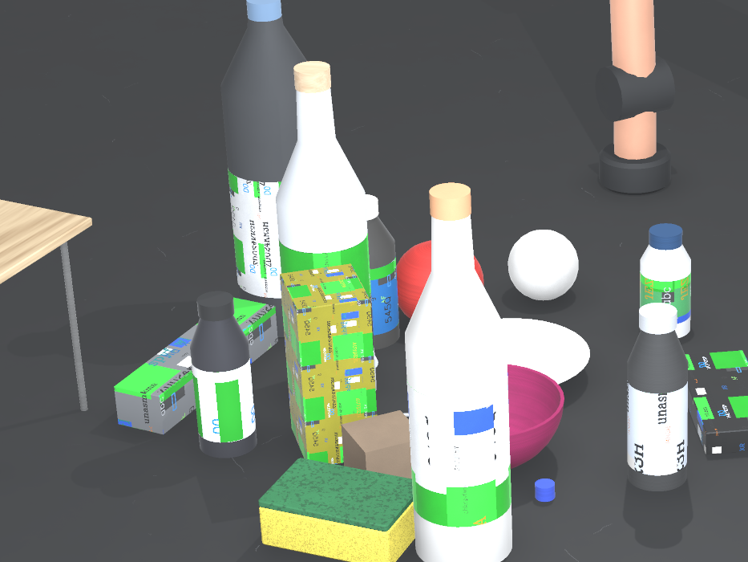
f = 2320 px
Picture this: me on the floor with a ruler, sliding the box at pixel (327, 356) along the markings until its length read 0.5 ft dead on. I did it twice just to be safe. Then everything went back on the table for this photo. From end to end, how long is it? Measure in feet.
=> 0.5 ft
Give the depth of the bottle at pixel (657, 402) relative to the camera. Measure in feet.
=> 5.7 ft
